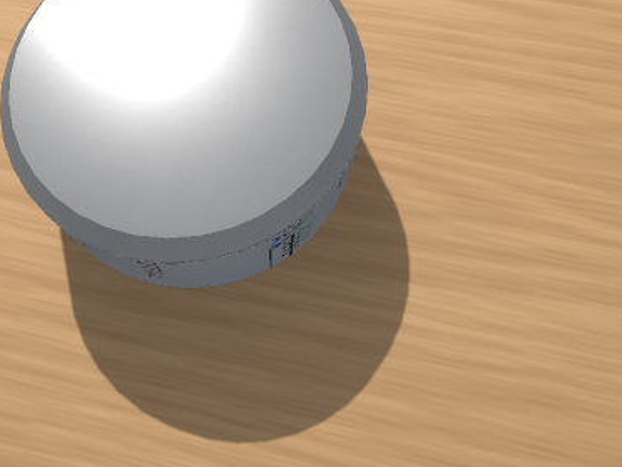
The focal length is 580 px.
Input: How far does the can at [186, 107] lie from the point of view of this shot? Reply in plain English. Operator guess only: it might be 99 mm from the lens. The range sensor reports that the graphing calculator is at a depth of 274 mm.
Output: Along the camera's viewing axis, the can at [186, 107] is 124 mm out.
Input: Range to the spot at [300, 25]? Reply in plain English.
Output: In camera coordinates, the spot at [300, 25] has a depth of 132 mm.
